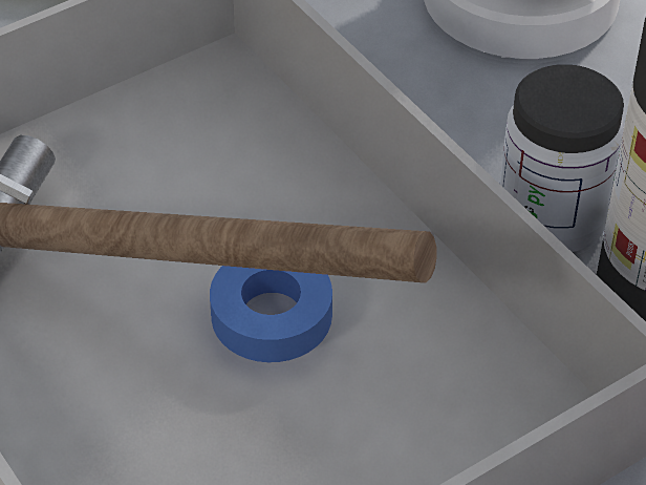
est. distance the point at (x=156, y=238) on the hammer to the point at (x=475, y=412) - 18.7 centimeters
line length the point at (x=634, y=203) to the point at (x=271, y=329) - 19.8 centimeters
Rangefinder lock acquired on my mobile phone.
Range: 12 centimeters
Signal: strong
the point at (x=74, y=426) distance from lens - 83.6 centimeters
